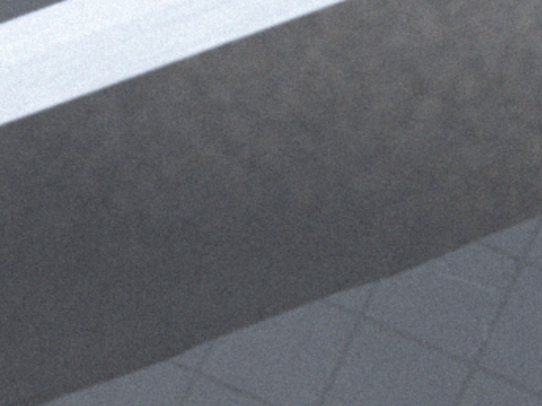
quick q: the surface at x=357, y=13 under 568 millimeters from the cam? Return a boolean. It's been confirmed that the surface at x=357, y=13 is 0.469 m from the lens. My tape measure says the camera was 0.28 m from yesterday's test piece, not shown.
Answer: True
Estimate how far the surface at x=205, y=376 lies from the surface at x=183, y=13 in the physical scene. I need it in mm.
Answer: 268 millimeters
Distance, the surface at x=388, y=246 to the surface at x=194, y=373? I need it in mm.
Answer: 179 millimeters
